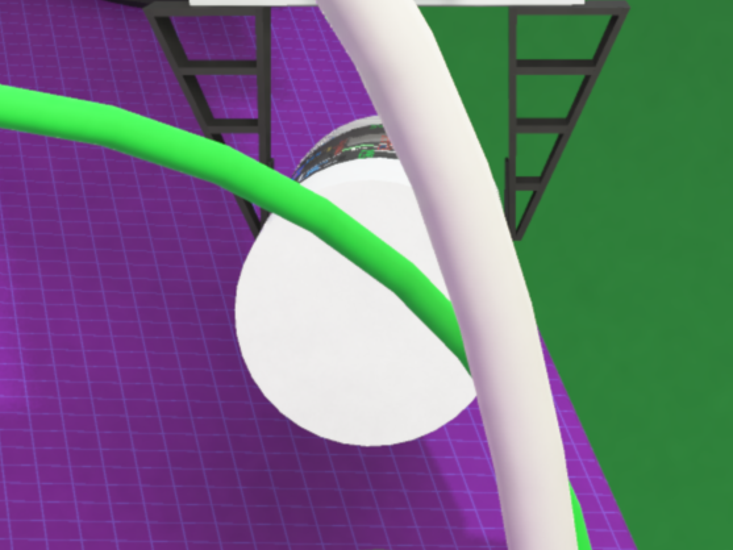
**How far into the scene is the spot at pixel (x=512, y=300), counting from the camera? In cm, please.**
The camera is 45.7 cm from the spot at pixel (x=512, y=300).

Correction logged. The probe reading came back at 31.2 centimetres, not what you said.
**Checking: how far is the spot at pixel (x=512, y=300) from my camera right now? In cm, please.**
31.2 cm from the camera.

